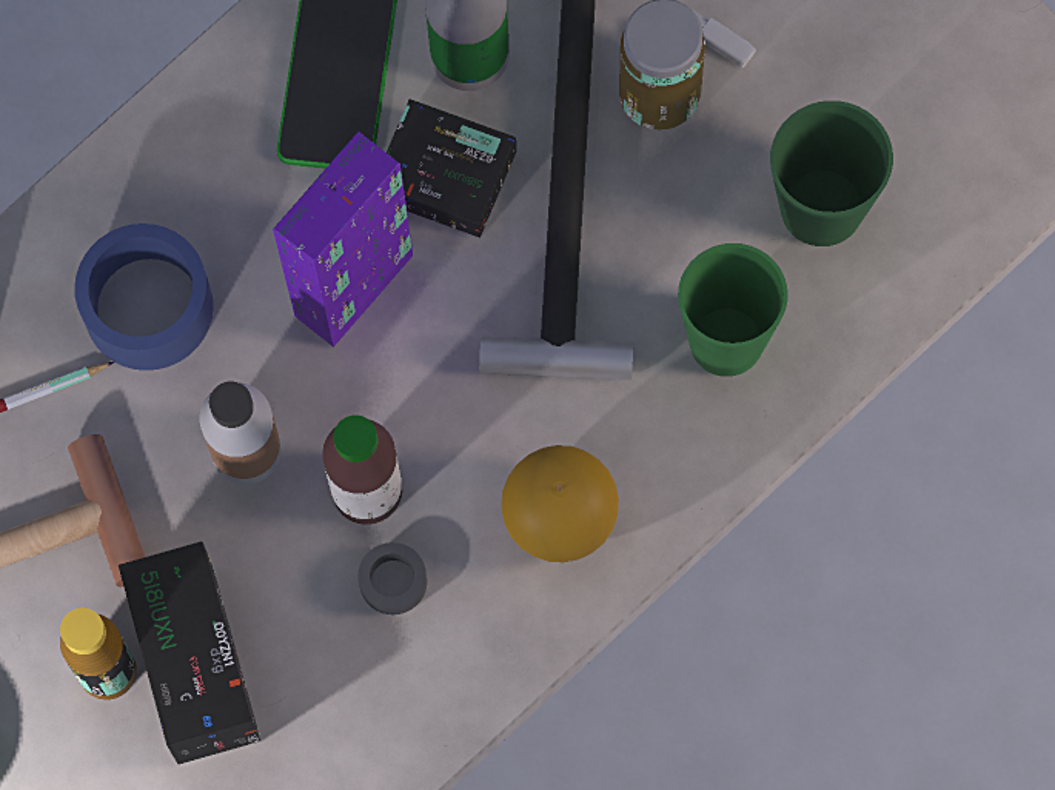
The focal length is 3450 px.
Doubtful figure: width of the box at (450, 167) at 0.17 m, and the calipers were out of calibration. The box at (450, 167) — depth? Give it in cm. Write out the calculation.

Physical size ≈ 8.7 cm
Edge pixels: (388, 147), (499, 188)
Size in pixels = √((499 − 388)² + (188 − 147)²) = 118 px
Distance = focal length × physical size ÷ size in pixels = 3450 × 8.7 ÷ 118 = 254.4 cm
